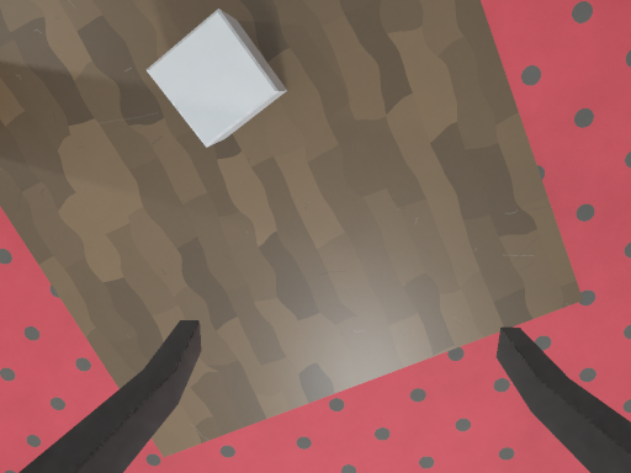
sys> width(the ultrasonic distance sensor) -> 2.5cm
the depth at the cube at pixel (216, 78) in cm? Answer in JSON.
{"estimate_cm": 22.5}
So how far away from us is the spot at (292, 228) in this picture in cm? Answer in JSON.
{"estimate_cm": 28.9}
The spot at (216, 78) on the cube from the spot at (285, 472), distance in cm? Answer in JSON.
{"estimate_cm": 26.1}
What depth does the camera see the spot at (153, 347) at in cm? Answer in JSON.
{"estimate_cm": 31.6}
